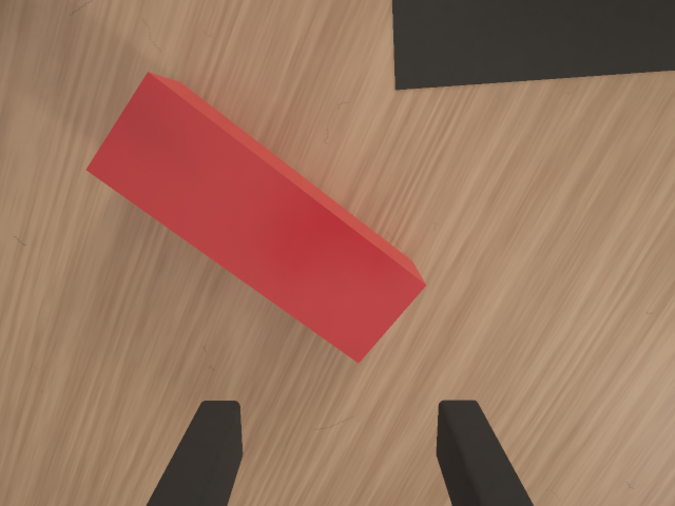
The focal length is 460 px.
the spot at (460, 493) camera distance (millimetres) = 90
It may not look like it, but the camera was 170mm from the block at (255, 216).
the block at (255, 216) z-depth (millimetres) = 170
